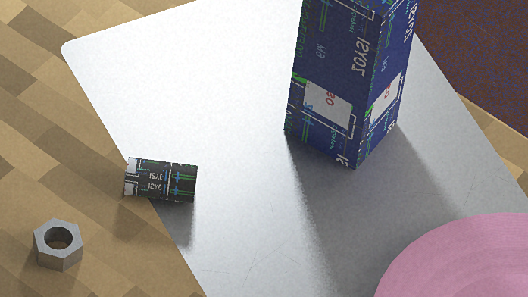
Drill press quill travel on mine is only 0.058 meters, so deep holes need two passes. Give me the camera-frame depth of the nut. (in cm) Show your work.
Physical size ≈ 4.2 cm
Opposite edges: (34, 251), (81, 239)
Apparent size = √((81 - 34)² + (251 - 239)²) = 49 px
Focal length ≈ 3200 px
Distance from the camera = focal length × physical size / apparent size = 3200 × 4.2 / 49 = 274.3 cm
